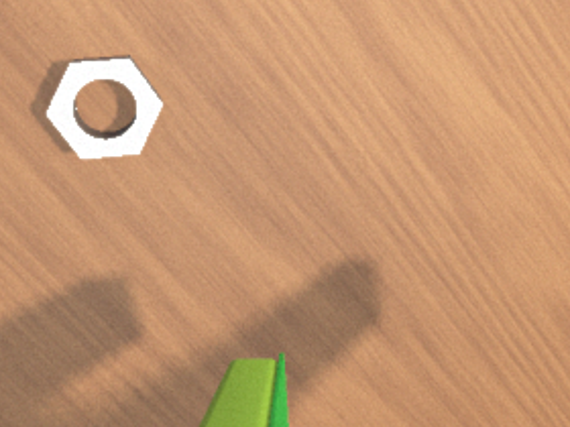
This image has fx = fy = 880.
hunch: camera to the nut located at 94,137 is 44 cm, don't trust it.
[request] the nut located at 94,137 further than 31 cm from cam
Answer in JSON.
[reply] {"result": false}
